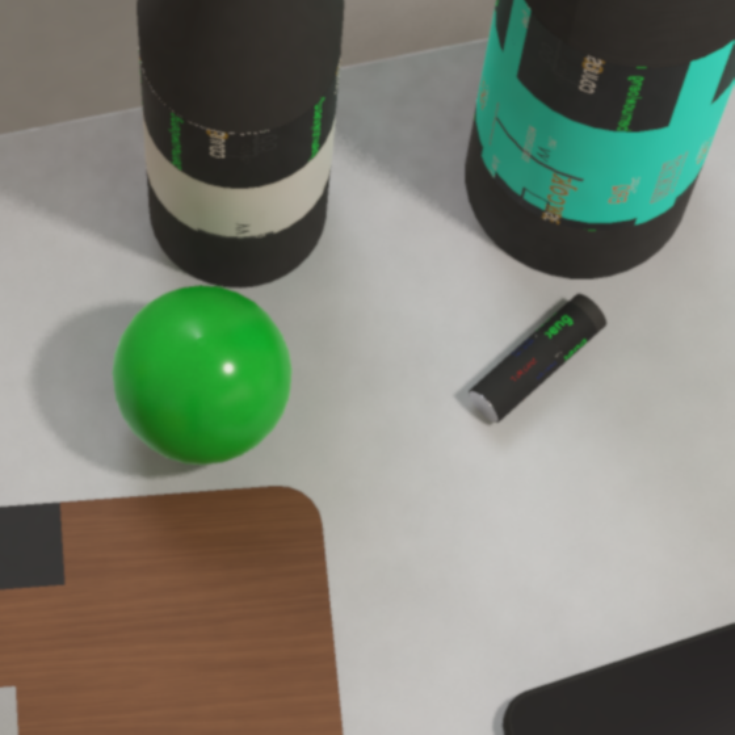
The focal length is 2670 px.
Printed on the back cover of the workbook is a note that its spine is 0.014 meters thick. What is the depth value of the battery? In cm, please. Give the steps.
Physical size: about 1.4 cm
Endpoints: (523, 341), (552, 373)
Size in the image = sqrt((552 - 523)^2 + (373 - 341)^2) = 43 px
Depth = focal length * physical size / size in the image = 2670 * 1.4 / 43 = 86.9 cm
